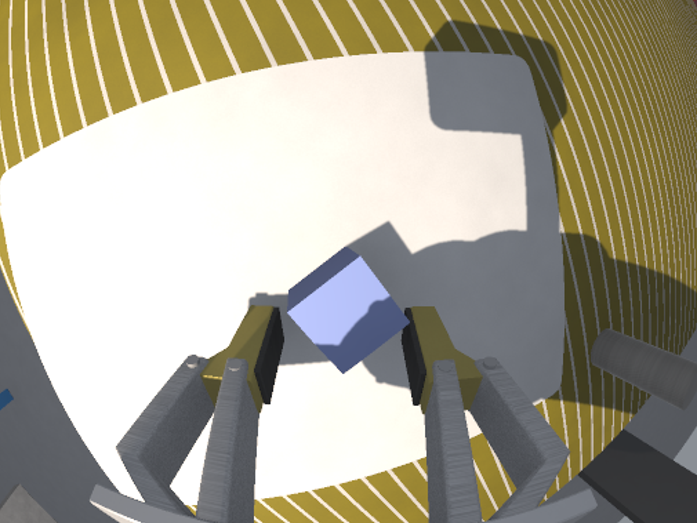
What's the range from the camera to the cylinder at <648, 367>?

0.125 m

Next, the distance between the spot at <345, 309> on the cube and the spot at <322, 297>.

0.009 m

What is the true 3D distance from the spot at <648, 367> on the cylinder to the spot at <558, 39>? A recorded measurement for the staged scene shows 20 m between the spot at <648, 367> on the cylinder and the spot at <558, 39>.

20 m can't be right. It looks like about 0.213 m.

